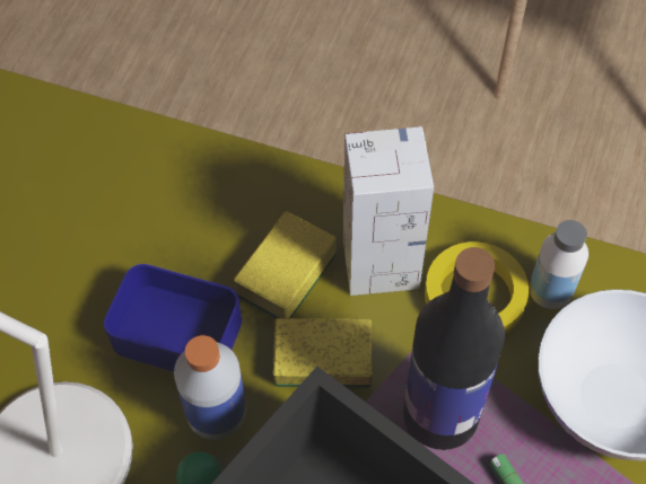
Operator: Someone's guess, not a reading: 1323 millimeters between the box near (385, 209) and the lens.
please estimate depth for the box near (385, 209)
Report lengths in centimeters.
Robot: 100.6
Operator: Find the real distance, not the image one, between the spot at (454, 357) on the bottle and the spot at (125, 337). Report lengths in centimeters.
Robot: 35.4
